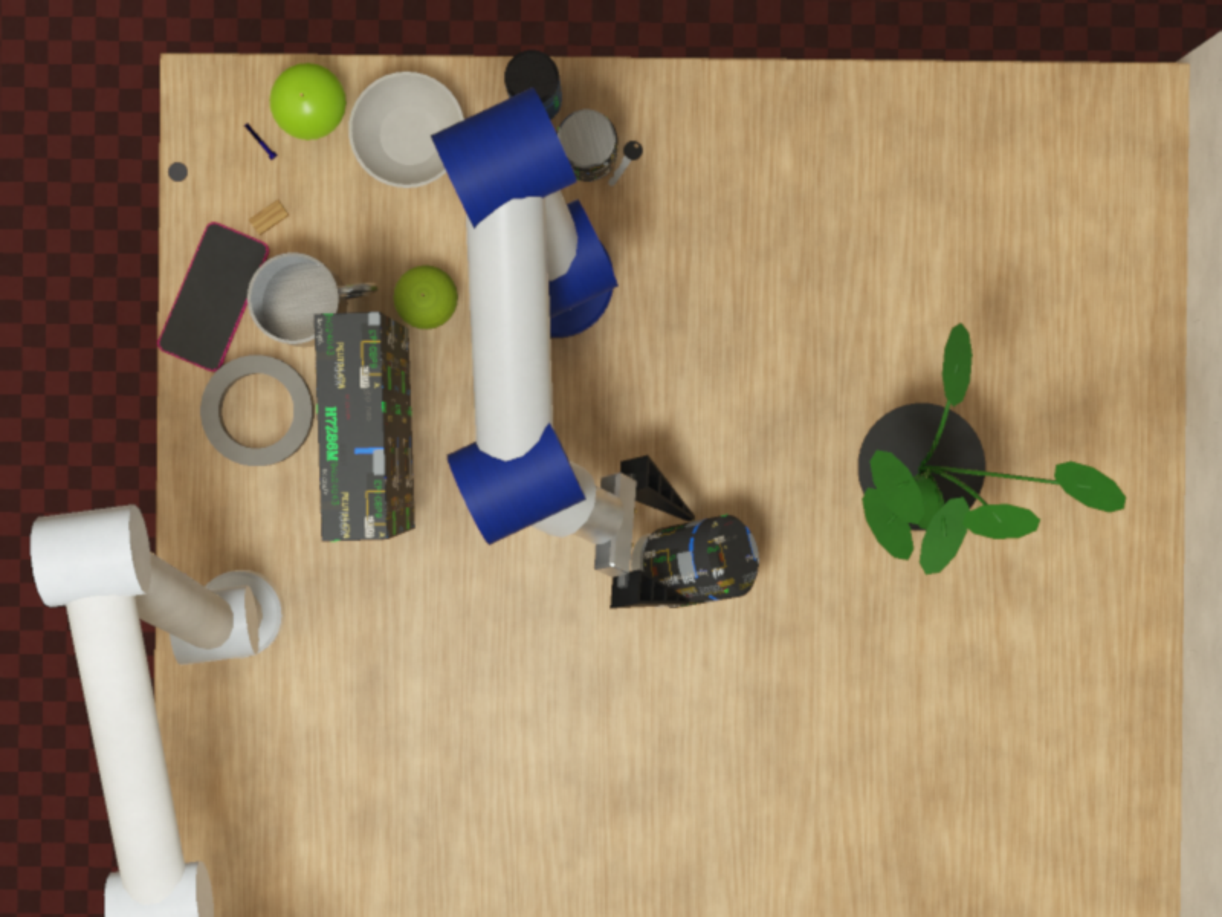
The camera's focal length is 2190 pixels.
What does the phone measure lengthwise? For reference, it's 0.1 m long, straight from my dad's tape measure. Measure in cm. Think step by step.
Actual span = 10.0 cm (your figure)
No estimate is needed, so the answer is 10.0 cm.
